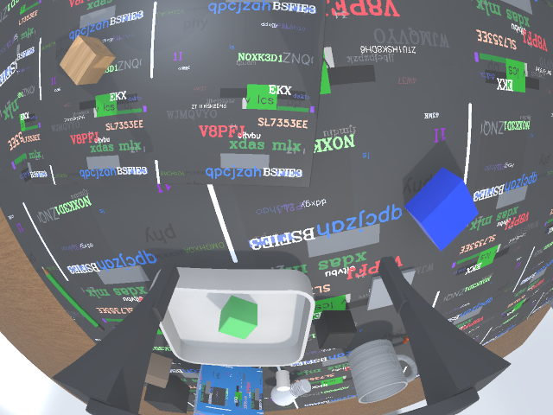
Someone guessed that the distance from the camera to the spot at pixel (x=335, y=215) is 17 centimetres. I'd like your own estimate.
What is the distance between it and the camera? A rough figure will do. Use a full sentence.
The z-distance from the camera to the spot at pixel (x=335, y=215) is 21 centimetres.
